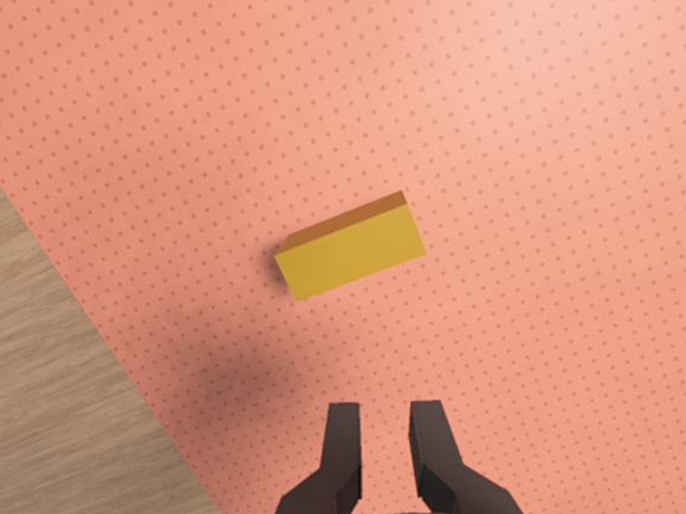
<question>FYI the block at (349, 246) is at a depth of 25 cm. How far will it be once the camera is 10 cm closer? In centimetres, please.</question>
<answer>15</answer>
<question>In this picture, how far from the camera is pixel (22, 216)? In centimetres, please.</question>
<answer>30.4</answer>
